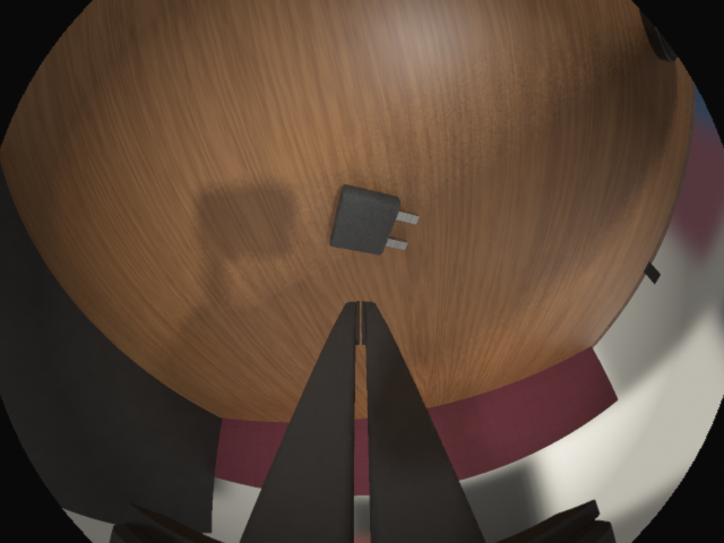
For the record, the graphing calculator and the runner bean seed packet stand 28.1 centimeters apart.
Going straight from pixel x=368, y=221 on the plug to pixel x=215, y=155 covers 11.2 centimeters.
